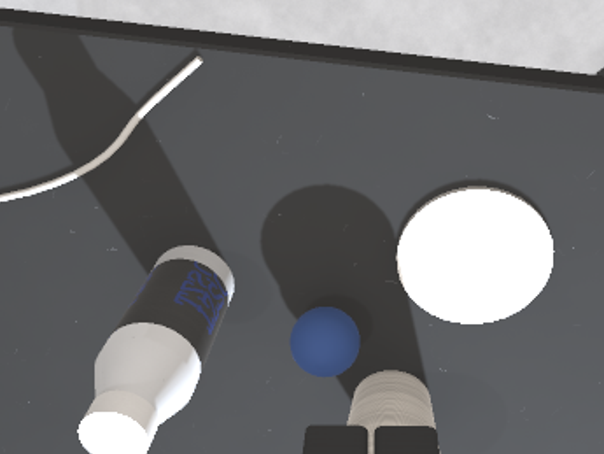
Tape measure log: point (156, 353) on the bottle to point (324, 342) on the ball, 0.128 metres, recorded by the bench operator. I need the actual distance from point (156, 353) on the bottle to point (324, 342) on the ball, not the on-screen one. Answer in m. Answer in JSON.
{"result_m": 0.128}
